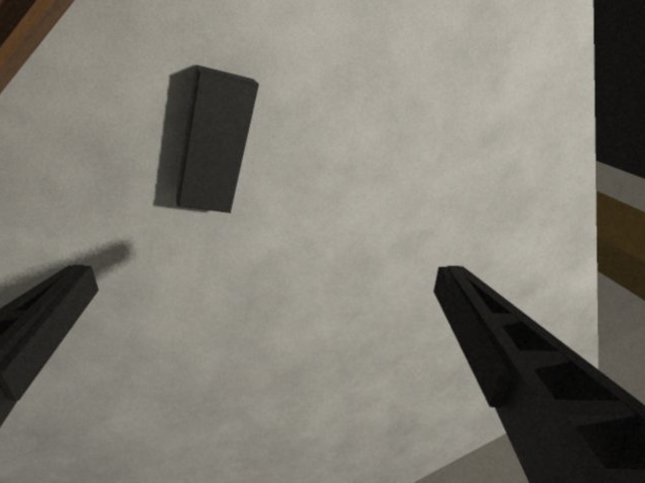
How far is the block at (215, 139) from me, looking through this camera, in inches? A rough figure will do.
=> Around 7 inches.
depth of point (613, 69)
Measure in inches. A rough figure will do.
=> Around 24 inches.
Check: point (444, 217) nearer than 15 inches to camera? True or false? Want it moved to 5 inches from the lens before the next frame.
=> True.
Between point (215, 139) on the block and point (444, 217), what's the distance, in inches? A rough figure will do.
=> Around 6 inches.
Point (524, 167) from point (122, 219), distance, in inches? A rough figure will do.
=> Around 10 inches.
